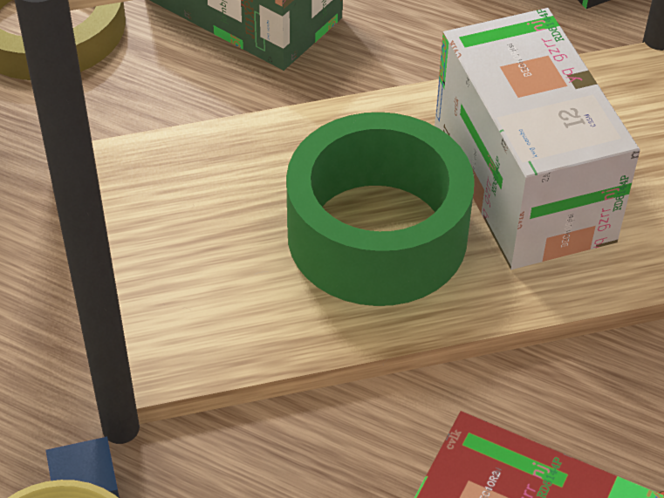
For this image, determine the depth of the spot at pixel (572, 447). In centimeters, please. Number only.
77.1
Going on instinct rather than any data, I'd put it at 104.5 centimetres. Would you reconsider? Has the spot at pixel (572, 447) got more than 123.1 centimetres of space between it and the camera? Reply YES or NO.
NO
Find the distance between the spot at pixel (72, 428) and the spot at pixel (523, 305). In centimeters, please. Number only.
25.4
